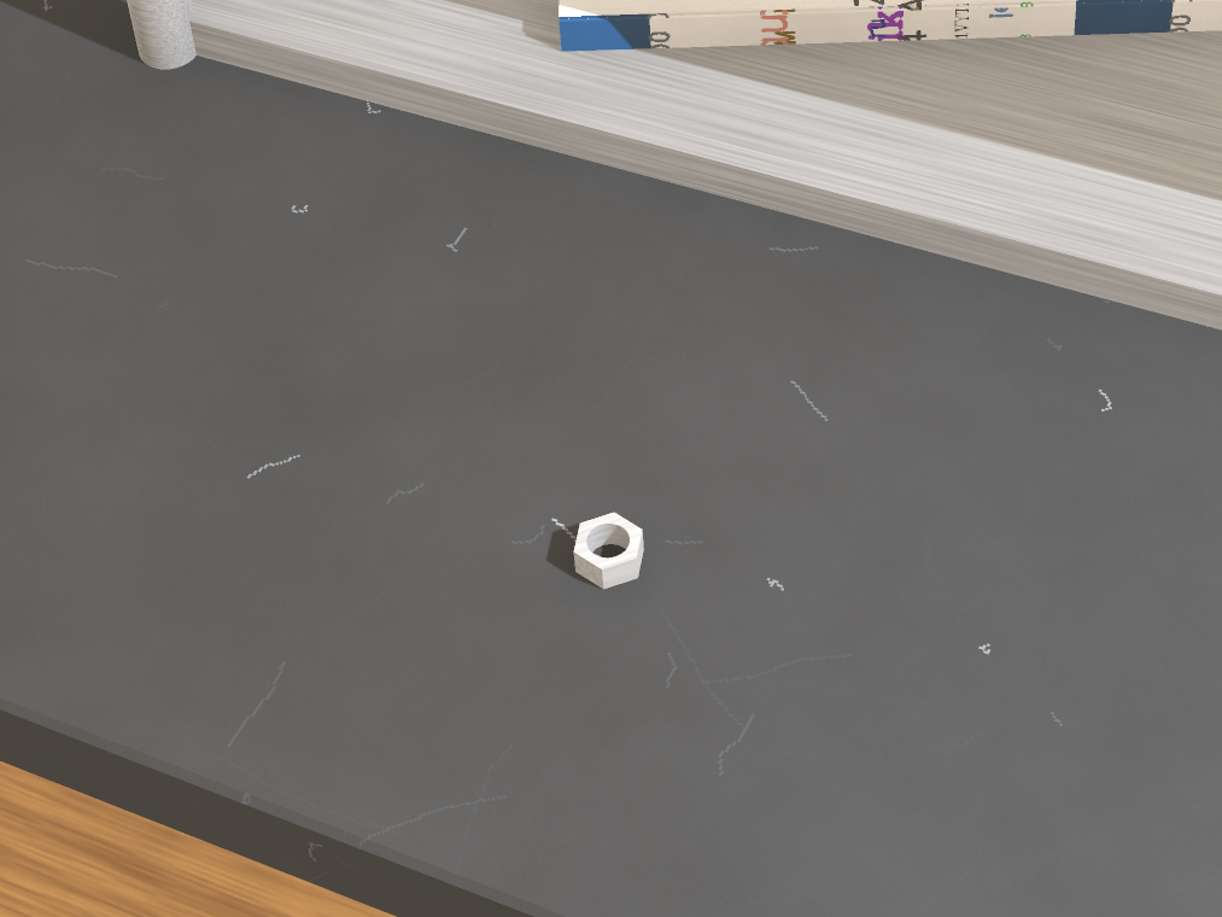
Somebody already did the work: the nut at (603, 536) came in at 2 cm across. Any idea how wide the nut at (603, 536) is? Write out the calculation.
Physical size = 2.0 cm (as stated)
So the width is 2.0 cm.
